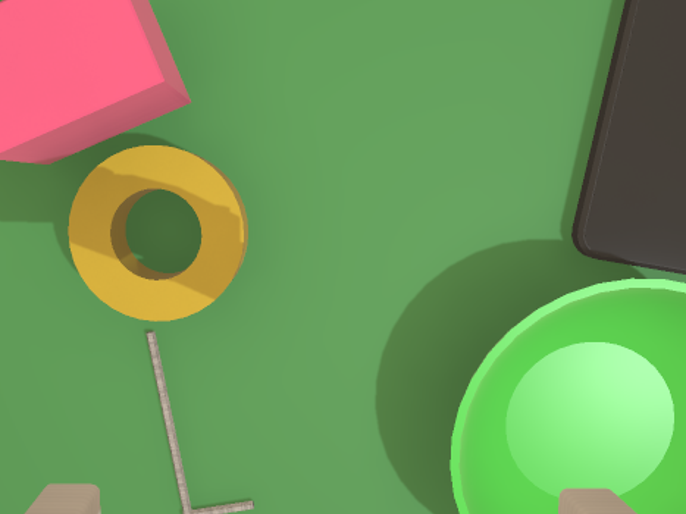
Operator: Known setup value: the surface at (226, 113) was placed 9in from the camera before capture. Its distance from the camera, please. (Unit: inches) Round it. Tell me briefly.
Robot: According to the information above, 9in.
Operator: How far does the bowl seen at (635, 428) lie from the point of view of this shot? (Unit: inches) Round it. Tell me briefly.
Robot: The depth is 10in.
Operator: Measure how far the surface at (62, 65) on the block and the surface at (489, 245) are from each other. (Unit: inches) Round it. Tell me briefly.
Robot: 6in
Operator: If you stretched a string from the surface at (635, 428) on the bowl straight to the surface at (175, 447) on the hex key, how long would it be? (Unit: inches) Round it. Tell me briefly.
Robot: It comes to 7in.
